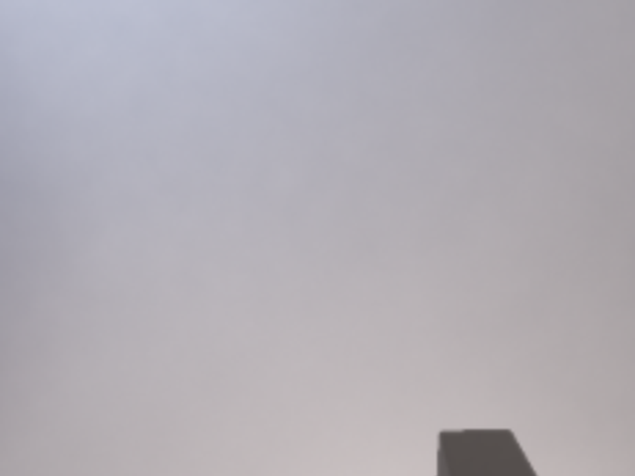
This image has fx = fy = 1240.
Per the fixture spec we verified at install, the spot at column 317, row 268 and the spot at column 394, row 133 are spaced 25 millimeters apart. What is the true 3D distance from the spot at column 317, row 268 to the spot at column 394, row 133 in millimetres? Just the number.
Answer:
25
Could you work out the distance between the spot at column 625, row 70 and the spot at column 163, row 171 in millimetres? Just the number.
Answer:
70
